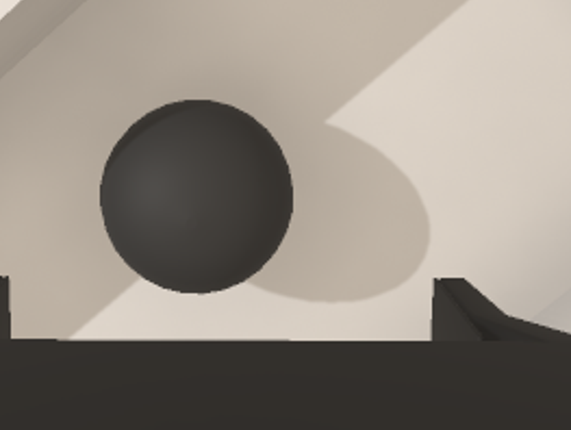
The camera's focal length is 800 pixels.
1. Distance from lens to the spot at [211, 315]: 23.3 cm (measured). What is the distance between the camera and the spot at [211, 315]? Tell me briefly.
23.3 cm from the camera.
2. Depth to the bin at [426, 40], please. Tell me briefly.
The depth is 21.4 cm.
